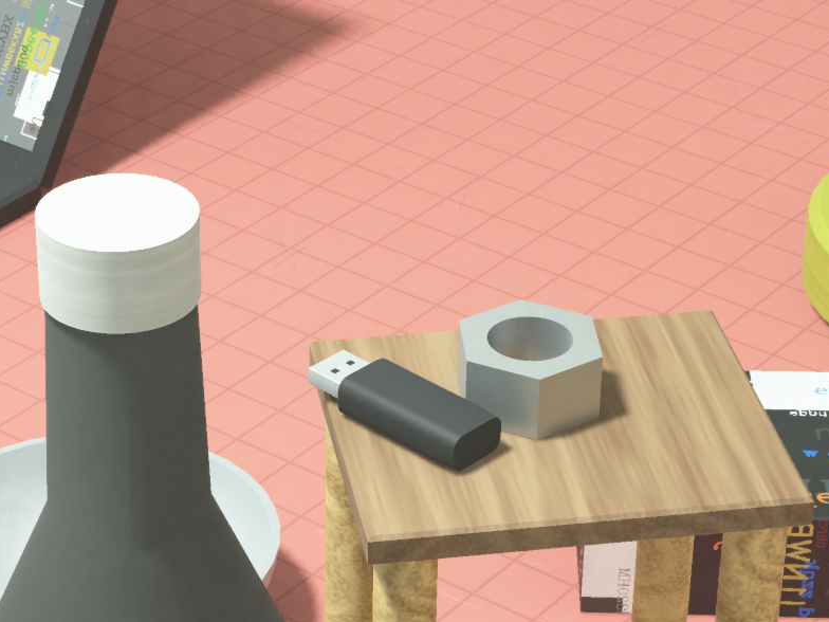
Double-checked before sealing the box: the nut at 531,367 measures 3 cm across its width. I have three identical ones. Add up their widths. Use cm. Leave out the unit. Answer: 9
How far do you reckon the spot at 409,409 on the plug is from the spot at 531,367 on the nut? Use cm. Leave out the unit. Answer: 2.7
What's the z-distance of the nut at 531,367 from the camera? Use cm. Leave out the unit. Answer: 60.1
